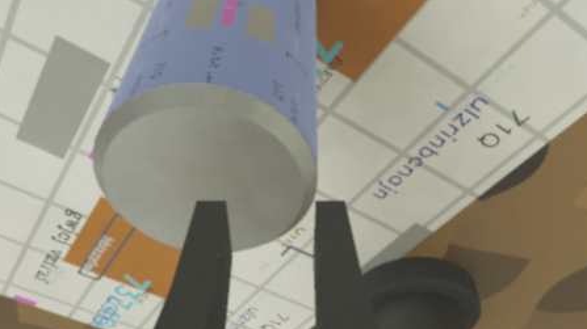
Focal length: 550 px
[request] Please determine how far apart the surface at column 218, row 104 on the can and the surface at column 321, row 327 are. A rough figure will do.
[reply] approx. 7 centimetres
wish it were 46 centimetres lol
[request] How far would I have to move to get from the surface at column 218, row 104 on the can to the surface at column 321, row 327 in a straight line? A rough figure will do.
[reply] approx. 7 centimetres
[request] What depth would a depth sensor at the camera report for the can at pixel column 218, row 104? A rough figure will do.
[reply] approx. 14 centimetres
